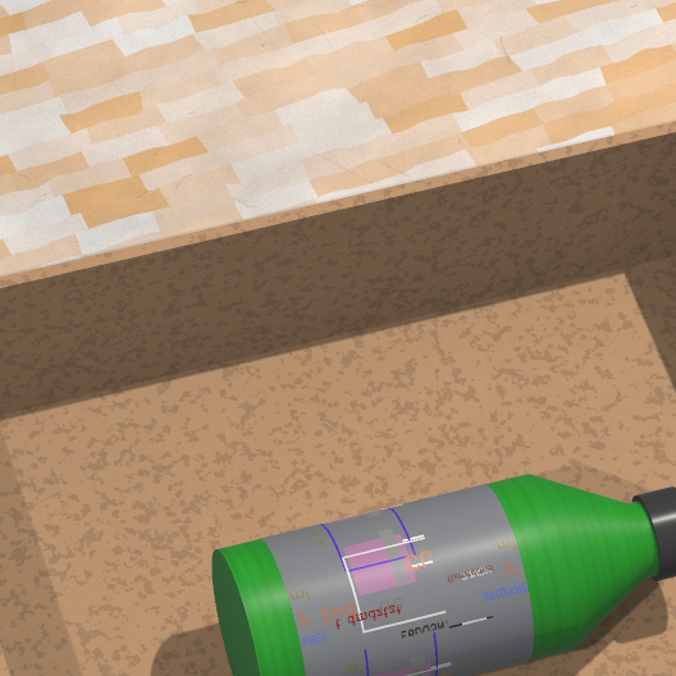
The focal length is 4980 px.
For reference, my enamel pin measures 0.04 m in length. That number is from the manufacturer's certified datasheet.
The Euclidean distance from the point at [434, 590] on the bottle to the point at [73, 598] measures 0.14 m.
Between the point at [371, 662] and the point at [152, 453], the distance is 0.14 m.
